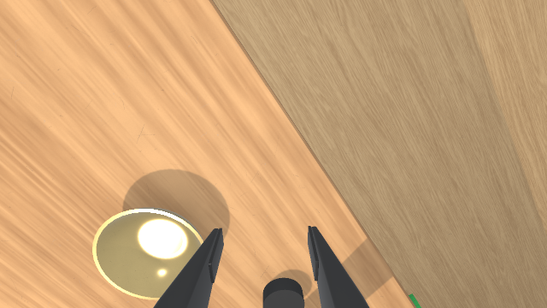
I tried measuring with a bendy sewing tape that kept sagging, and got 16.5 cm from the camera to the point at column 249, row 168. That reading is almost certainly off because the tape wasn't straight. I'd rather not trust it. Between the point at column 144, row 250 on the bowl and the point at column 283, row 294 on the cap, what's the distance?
around 14.3 cm
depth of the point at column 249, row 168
around 22.4 cm
